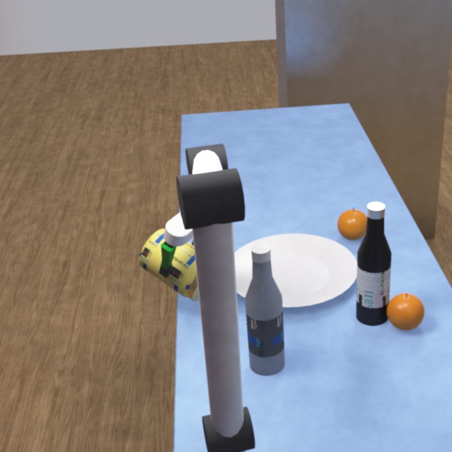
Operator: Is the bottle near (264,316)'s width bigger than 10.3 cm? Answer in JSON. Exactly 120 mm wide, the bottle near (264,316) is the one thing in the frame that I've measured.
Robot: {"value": true}
